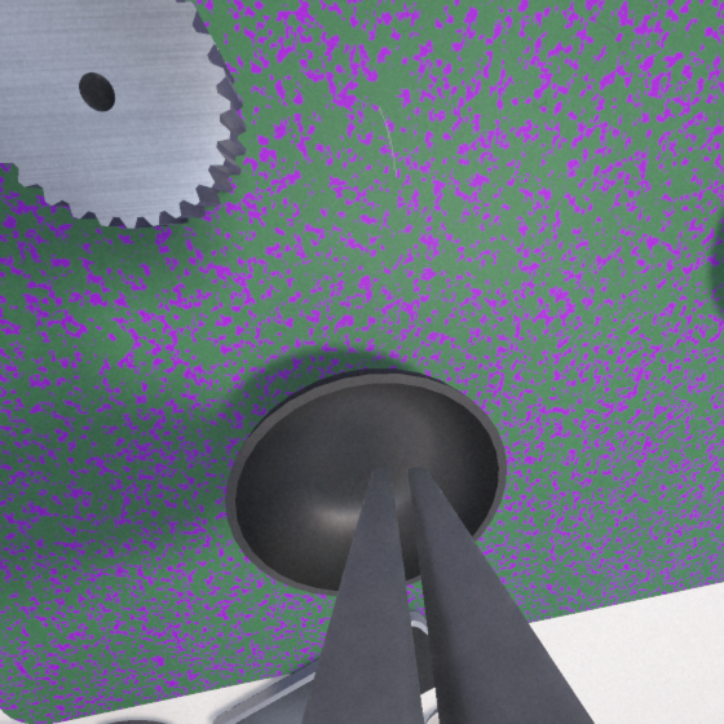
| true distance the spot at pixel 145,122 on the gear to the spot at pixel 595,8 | 12.3 centimetres |
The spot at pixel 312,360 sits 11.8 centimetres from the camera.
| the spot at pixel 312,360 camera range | 11.8 centimetres |
